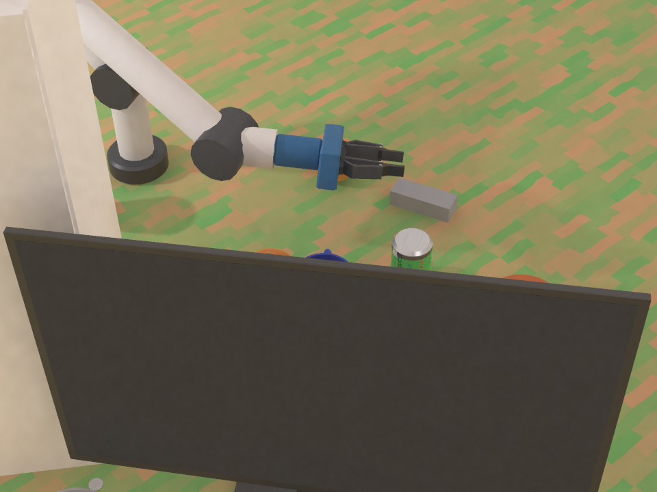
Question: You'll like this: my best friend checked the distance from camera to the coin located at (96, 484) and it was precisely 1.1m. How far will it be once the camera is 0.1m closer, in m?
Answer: Going by the figure you gave, it's 1m.

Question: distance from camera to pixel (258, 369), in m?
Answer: 0.897m.

